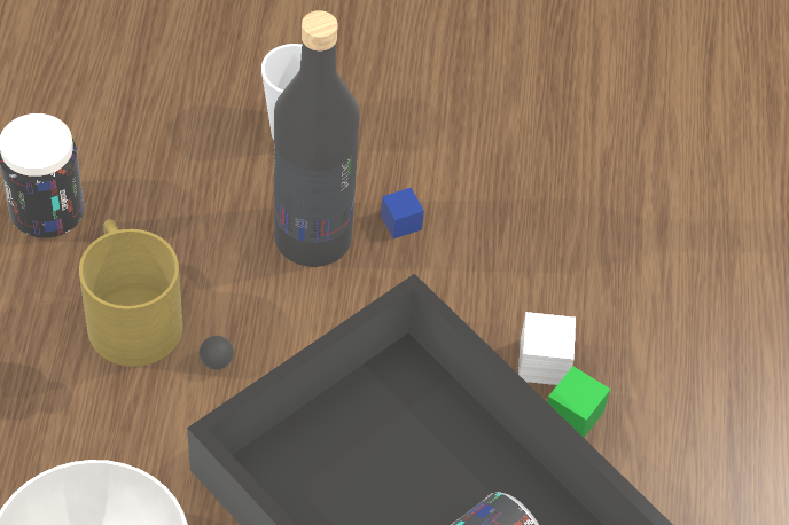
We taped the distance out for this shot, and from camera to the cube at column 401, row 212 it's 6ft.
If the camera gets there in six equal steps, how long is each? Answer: It works out to 1ft.
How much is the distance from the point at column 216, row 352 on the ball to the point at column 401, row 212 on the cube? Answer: It comes to 0.8ft.
